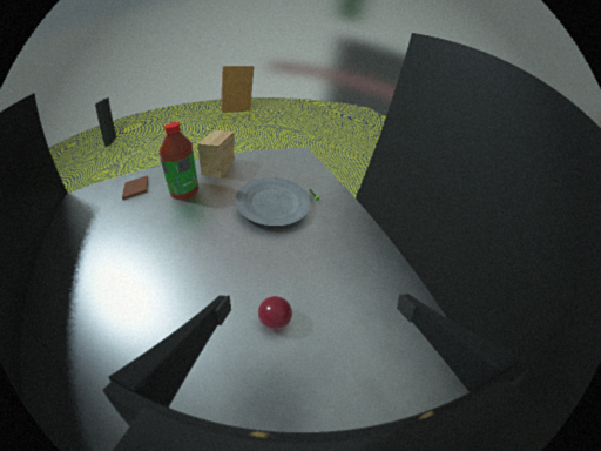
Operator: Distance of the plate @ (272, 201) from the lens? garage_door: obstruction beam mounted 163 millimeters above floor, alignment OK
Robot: 405 millimeters
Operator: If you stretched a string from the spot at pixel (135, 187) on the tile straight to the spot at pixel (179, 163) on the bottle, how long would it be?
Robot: 172 millimeters
